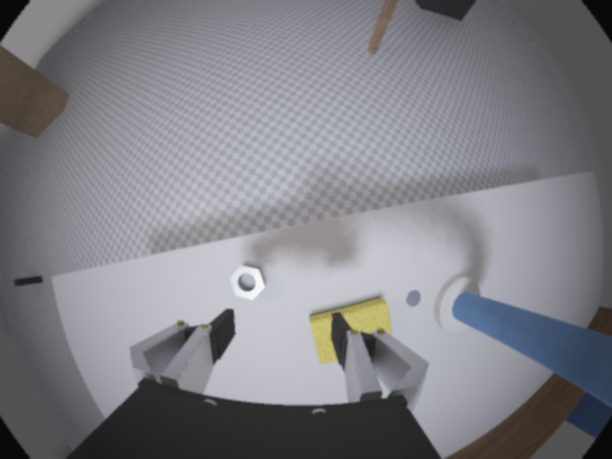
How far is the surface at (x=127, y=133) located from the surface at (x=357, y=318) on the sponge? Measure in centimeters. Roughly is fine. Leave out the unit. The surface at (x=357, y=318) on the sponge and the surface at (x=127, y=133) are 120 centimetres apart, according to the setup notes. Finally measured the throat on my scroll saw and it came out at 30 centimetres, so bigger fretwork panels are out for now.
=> 120
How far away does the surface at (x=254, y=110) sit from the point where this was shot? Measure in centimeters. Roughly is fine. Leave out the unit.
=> 78
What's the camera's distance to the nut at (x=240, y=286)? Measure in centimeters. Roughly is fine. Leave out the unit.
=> 21
